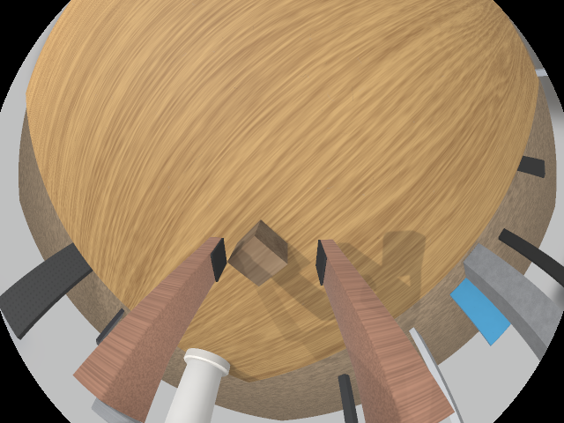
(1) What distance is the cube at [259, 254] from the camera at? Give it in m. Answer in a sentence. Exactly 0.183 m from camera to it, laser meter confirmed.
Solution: Relative to the camera, the cube at [259, 254] sits at a depth of 0.183 m.
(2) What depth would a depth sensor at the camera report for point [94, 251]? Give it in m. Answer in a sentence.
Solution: The distance between the lens and point [94, 251] is 0.259 m.
